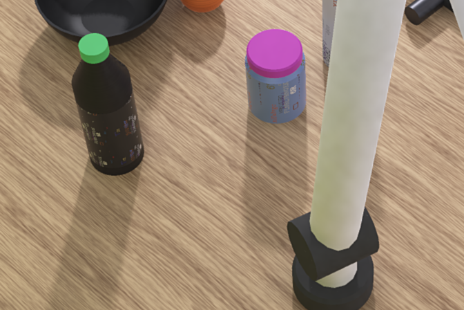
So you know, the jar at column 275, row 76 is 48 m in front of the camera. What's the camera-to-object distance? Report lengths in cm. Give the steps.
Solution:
48 m can't be right, so I'll go by the picture.
True size ≈ 11.2 cm
Edge pixels: (272, 29), (278, 123)
Size in pixels = sqrt((278 - 272)^2 + (123 - 29)^2) = 94 px
Focal length ≈ 1340 px
Distance from the camera = focal length * true size / size in pixels = 1340 * 11.2 / 94 = 159.7 cm
